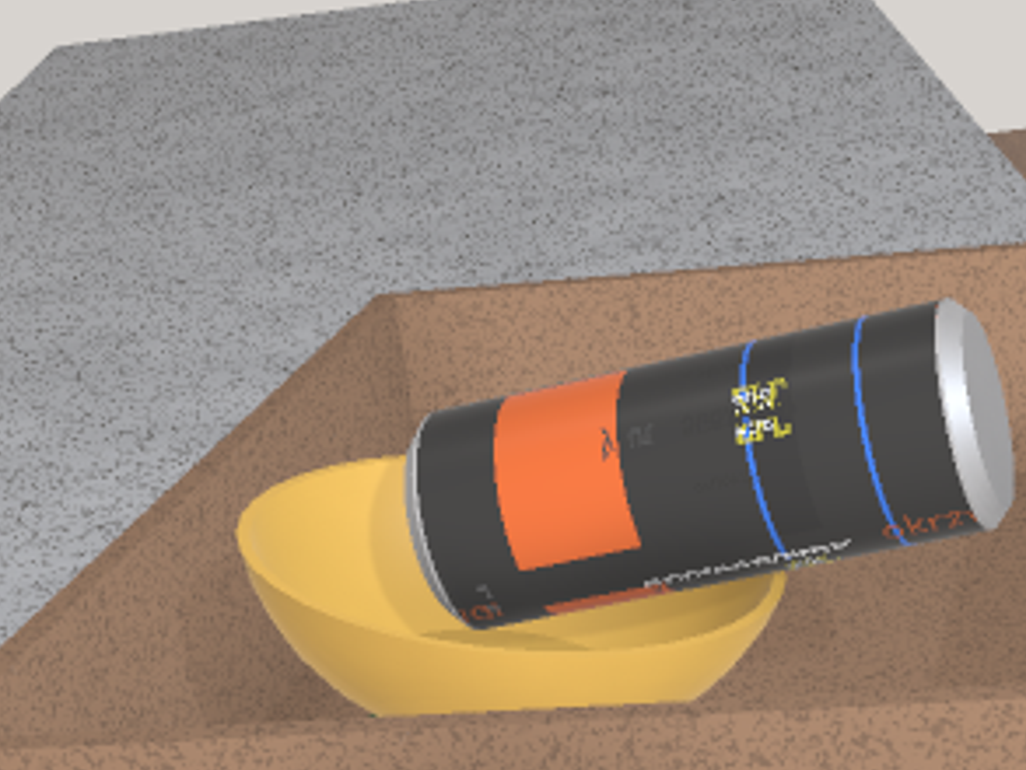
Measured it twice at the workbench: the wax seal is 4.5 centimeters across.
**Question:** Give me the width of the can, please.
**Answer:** The can measures 5.1 centimeters across.

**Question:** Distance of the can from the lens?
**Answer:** The can sits 64.1 centimeters from the camera.

